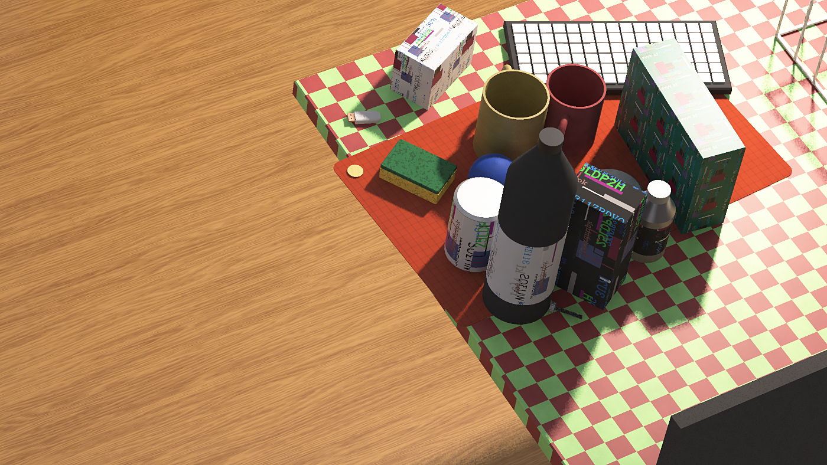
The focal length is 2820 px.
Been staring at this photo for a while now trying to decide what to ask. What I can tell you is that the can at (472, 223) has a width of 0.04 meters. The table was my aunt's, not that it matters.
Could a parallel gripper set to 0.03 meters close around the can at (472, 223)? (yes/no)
No.

